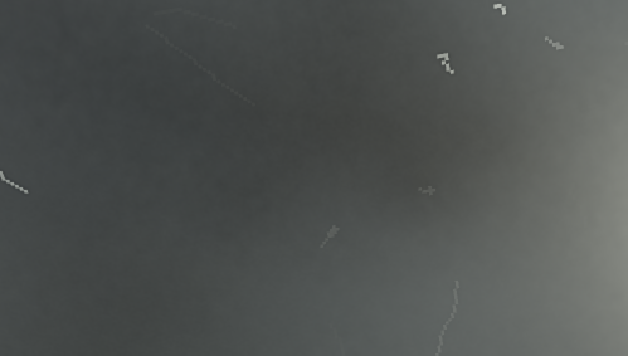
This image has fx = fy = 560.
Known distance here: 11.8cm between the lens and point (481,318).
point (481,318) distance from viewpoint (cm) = 11.8
